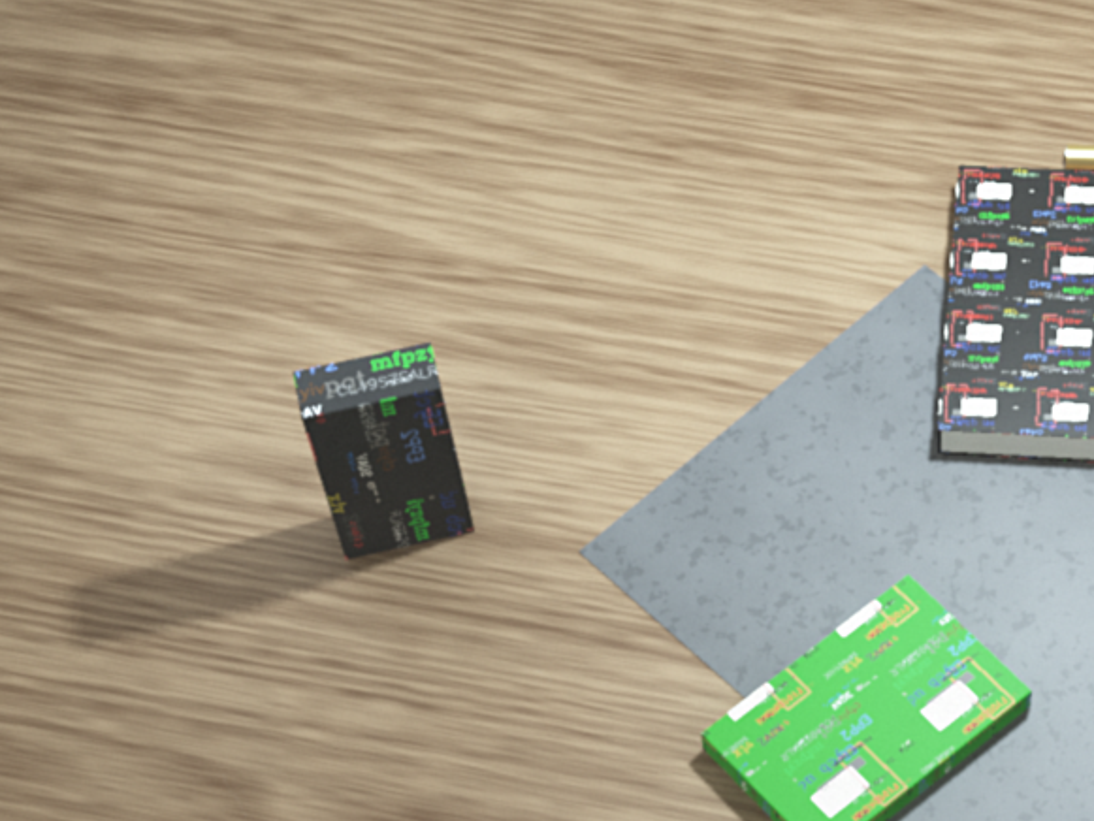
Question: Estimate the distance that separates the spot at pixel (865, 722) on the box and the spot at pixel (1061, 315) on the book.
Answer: 35 centimetres

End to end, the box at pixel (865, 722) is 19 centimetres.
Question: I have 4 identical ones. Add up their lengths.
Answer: 76 centimetres

